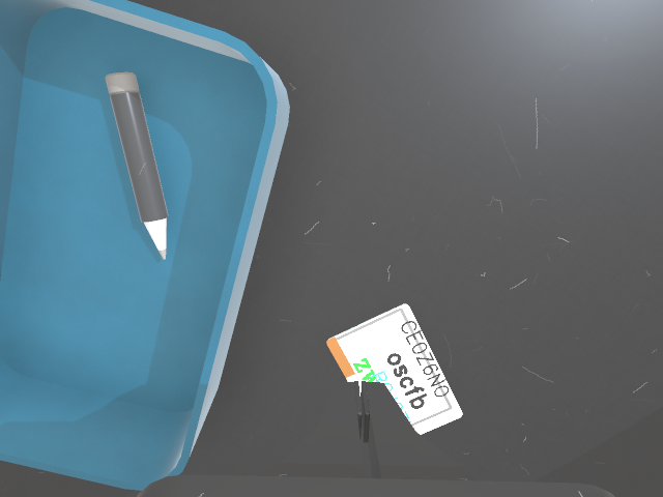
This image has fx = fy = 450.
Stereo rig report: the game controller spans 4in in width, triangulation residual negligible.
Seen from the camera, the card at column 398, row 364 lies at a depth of 11in.
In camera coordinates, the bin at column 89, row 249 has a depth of 10in.
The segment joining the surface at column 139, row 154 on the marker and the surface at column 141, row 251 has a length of 2in.
